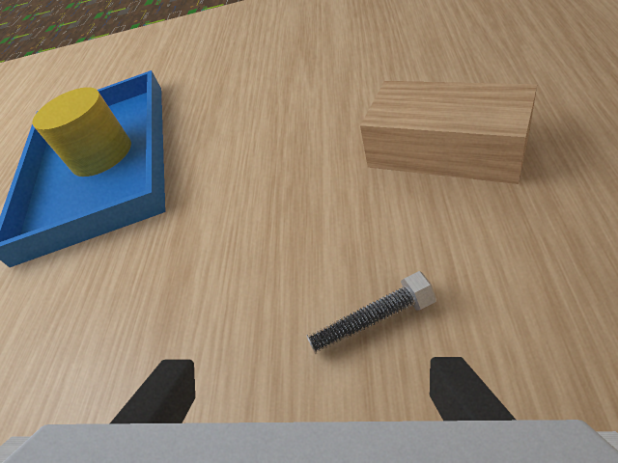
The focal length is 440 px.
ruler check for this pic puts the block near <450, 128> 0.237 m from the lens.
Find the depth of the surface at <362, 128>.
0.258 m.
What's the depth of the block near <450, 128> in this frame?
0.237 m.
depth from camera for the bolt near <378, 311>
0.201 m.
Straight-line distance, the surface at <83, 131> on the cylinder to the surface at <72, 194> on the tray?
0.049 m.
